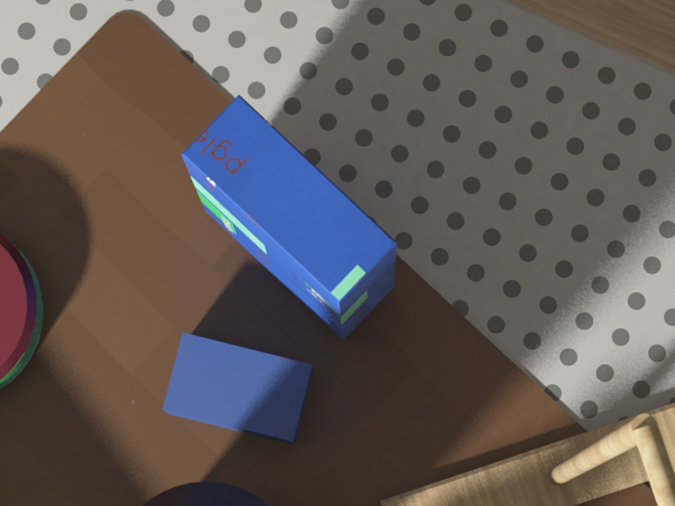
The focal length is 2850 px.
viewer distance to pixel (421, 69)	1.343m
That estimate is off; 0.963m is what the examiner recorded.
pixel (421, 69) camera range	0.963m
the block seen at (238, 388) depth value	0.925m
